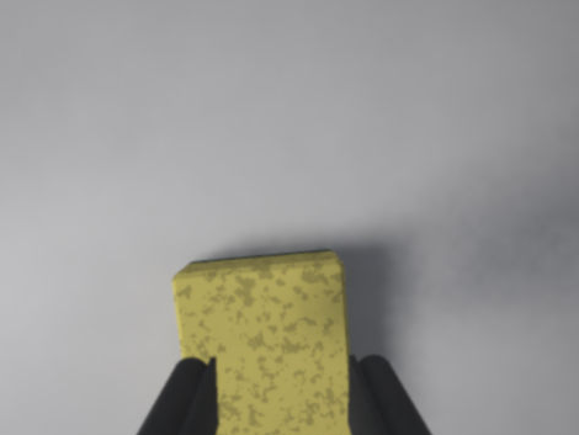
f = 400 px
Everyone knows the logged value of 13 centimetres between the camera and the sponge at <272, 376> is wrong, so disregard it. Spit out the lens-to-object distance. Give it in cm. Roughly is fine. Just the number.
16
